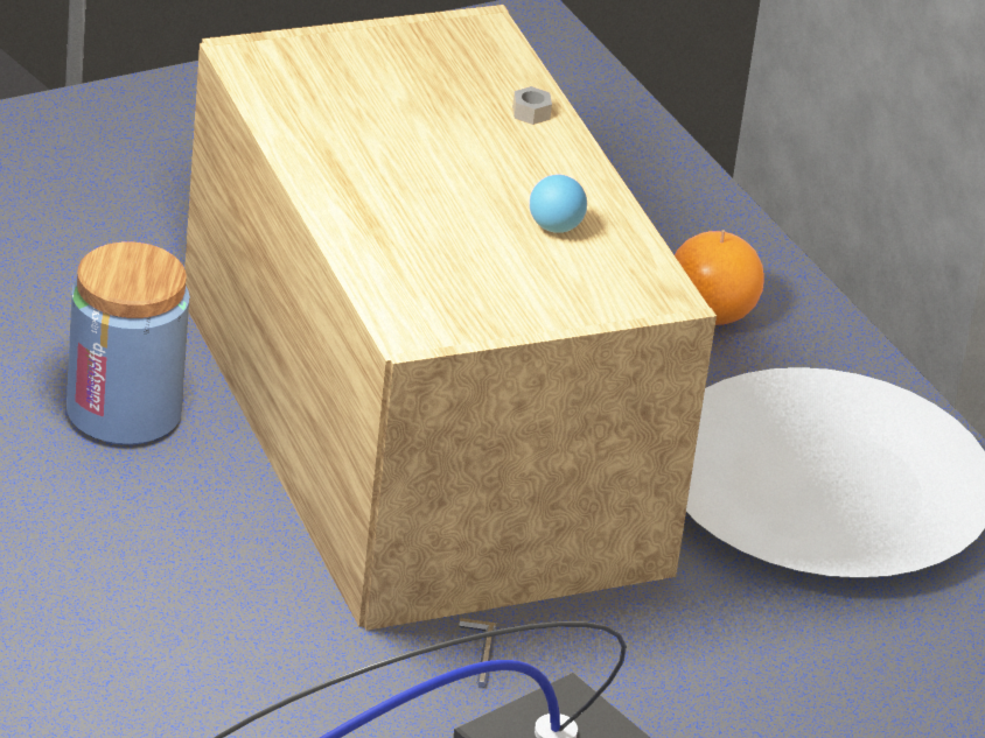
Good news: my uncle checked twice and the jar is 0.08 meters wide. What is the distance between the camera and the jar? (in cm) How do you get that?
Real size = 8.0 cm (your figure)
Edge pixels: (70, 341), (186, 346)
Apparent size = sqrt((186 - 70)^2 + (346 - 341)^2) = 116 px
Focal length ≈ 4430 px
Depth = focal length * real size / apparent size = 4430 * 8.0 / 116 = 305.5 cm
